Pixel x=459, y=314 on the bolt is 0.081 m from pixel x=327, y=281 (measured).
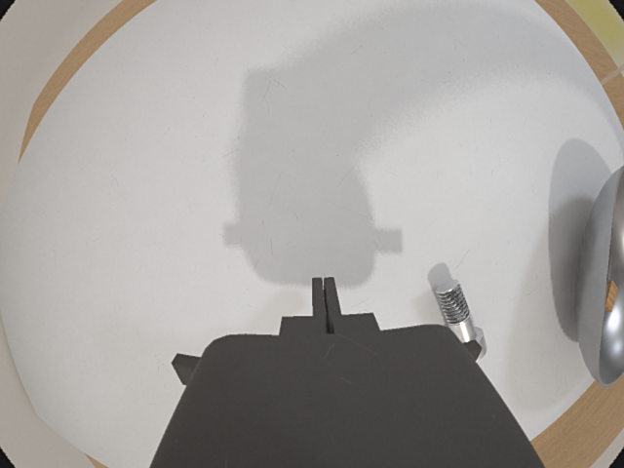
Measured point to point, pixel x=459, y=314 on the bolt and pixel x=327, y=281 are 0.081 m apart.
